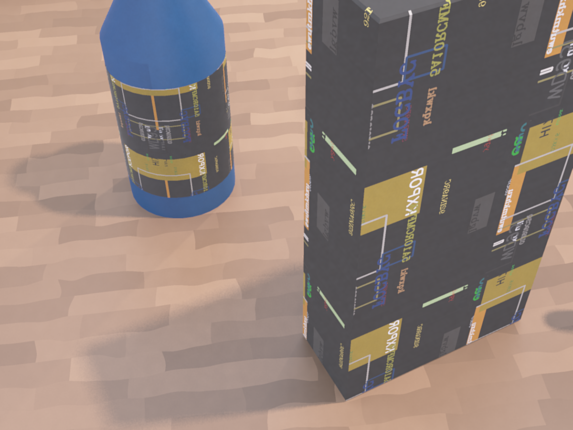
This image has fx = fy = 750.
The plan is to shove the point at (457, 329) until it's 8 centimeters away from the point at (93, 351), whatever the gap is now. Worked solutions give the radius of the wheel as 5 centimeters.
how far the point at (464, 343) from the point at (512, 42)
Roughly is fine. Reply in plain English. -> The direct distance between the point at (464, 343) and the point at (512, 42) works out to 16 centimeters.
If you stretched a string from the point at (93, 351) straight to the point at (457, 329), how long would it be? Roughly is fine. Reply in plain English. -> The vector from the point at (93, 351) to the point at (457, 329) has a length of 16 centimeters.
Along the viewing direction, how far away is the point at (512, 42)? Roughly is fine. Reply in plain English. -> The camera is separated from the point at (512, 42) by 22 centimeters.
